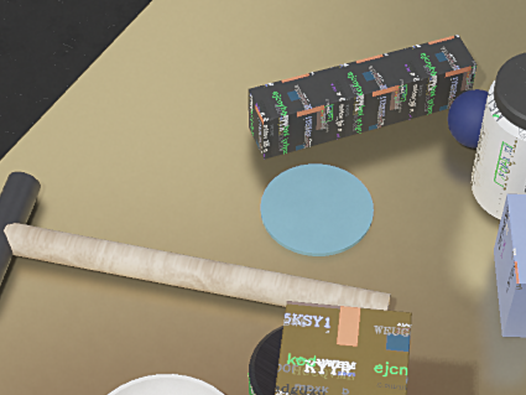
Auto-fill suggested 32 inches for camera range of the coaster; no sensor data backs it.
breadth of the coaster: 3.5 inches
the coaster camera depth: 42.2 inches
